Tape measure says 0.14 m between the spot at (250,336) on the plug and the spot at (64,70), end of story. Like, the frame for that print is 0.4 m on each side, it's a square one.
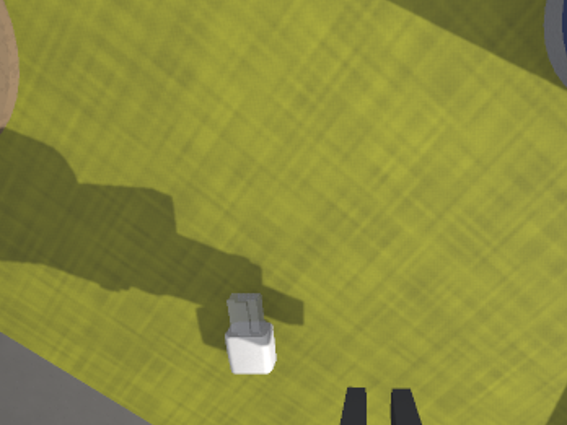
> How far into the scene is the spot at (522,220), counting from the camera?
Roughly 0.176 m.
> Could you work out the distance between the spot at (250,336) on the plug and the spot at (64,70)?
0.14 m.
